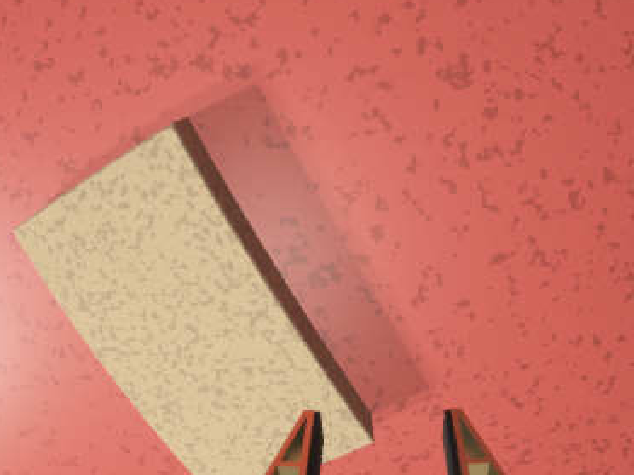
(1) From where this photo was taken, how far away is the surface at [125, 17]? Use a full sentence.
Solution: Seen from the camera, the surface at [125, 17] lies at a depth of 19.4 cm.
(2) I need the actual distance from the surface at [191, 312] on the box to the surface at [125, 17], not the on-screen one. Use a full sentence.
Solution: Going straight from the surface at [191, 312] on the box to the surface at [125, 17] covers 11.4 cm.
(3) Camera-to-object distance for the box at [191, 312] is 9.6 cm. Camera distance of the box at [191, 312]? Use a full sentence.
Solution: The camera sees the box at [191, 312] at a depth of 9.6 cm.
